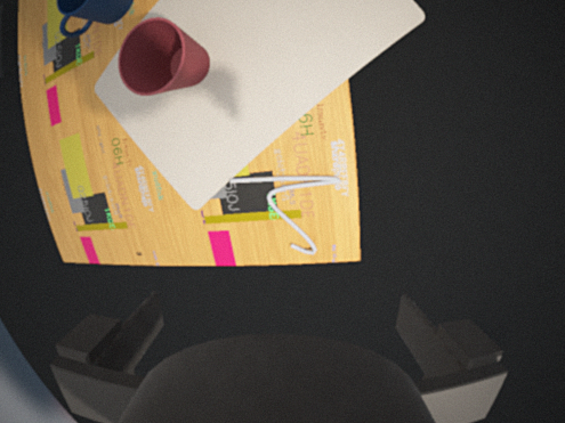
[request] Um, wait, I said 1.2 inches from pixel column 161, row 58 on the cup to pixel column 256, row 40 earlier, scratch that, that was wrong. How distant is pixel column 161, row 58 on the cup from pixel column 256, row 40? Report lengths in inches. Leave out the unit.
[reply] 4.9
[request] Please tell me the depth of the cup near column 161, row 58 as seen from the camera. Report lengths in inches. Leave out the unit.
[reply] 12.7
